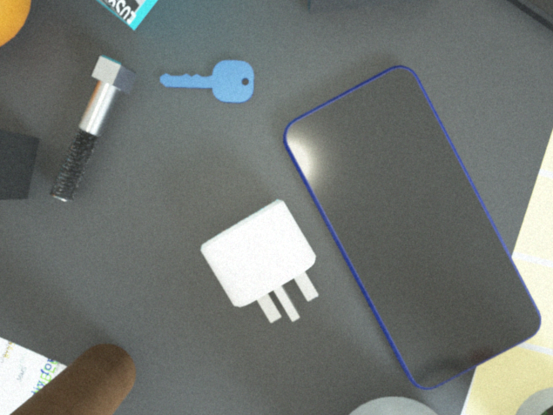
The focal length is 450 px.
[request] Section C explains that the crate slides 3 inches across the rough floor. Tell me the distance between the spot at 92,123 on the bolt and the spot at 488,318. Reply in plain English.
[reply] Straight-line distance, the spot at 92,123 on the bolt to the spot at 488,318: 8.8 inches.
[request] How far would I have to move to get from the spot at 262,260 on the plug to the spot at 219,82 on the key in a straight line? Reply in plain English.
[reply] Measured point to point, the spot at 262,260 on the plug and the spot at 219,82 on the key are 3.8 inches apart.
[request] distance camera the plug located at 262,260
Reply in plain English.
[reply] The plug located at 262,260 sits 8.1 inches from the camera.
